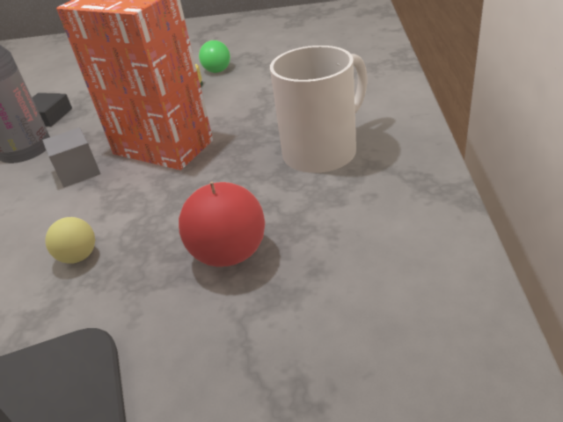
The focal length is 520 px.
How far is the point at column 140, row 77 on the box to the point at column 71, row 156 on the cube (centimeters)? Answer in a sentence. They're about 11.7 cm apart.
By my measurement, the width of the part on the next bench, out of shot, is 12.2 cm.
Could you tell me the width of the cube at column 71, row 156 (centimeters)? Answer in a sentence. My estimate is 4 cm.
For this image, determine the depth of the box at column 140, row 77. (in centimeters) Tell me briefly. Looks like 48.9 cm.
